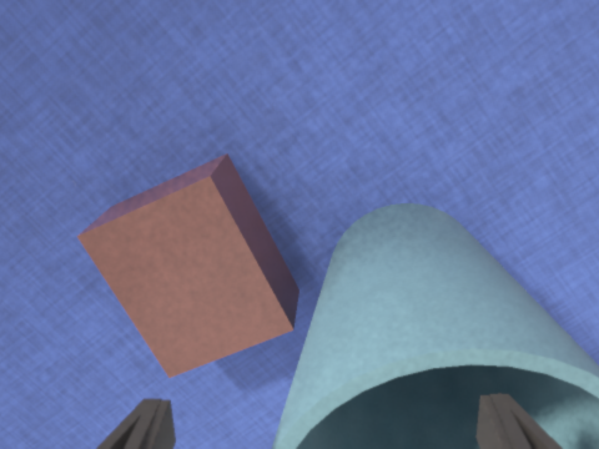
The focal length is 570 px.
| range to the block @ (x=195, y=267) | 18 cm. |
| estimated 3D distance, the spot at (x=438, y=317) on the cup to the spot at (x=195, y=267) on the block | 9 cm. |
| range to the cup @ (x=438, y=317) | 10 cm. |
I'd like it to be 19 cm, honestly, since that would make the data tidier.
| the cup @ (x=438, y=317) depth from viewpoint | 10 cm. |
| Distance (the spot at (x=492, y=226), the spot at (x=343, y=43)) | 8 cm. |
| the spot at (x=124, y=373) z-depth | 23 cm. |
